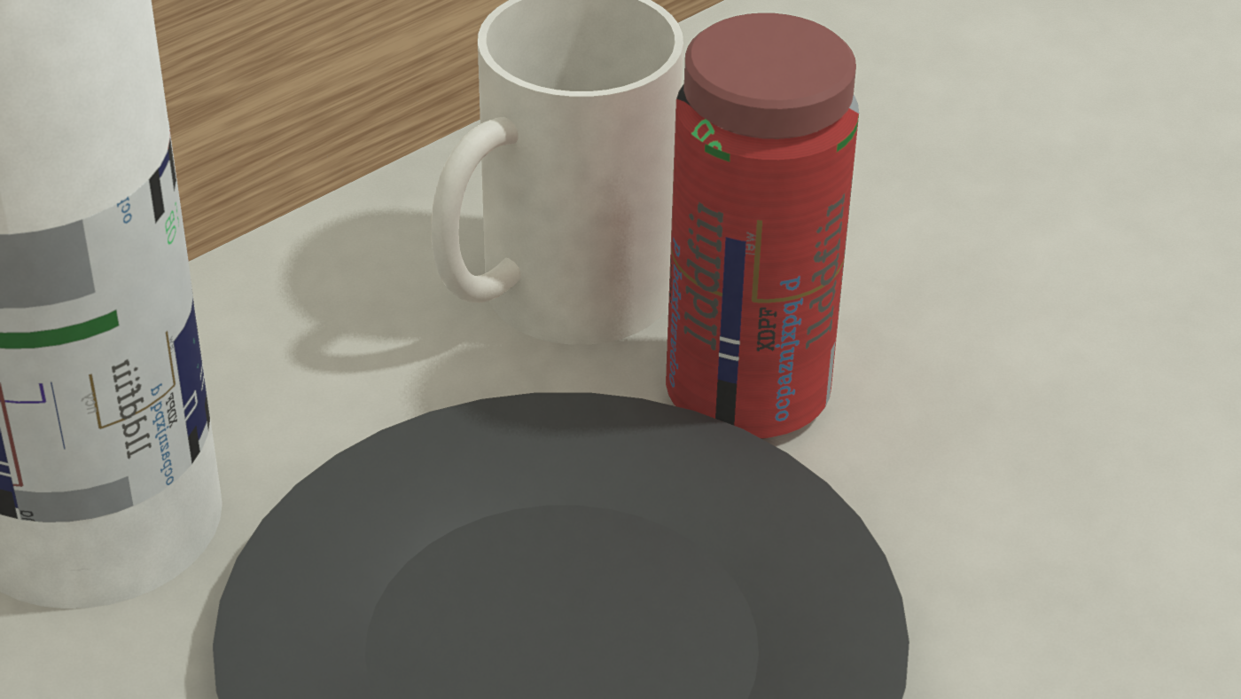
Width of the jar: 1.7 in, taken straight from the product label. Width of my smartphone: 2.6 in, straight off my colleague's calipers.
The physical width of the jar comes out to 1.7 in.
